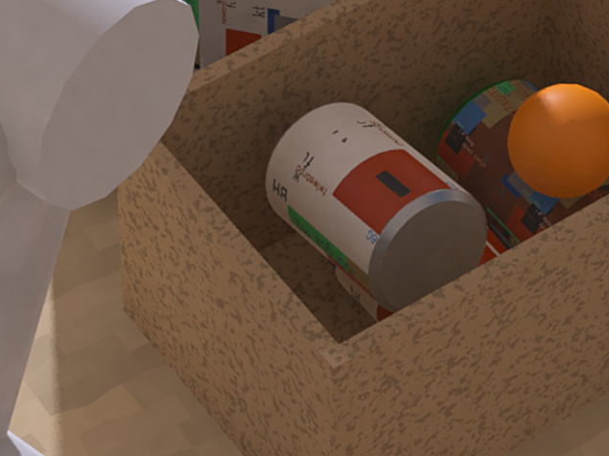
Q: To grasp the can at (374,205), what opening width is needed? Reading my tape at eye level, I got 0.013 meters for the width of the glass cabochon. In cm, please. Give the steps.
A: Distance from the camera ≈ 160.9 cm
Endpoints: (328, 258), (420, 155)
Apparent size = √((420 - 328)² + (258 - 155)²) = 138 px
Focal length ≈ 3080 px
Physical size = distance from the camera × apparent size / focal length = 160.9 × 138 / 3080 = 7.2 cm
